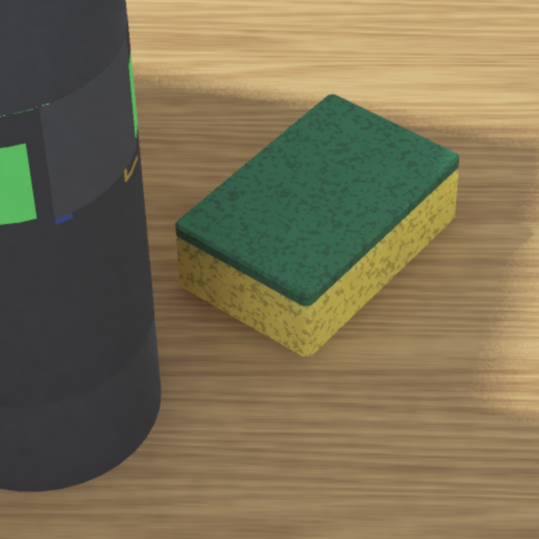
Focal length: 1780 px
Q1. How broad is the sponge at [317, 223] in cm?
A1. 6.3 centimeters.

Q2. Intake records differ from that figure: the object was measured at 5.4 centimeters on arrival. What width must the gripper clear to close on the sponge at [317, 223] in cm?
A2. 5.4 centimeters.

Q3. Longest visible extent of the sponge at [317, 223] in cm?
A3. 8 centimeters.

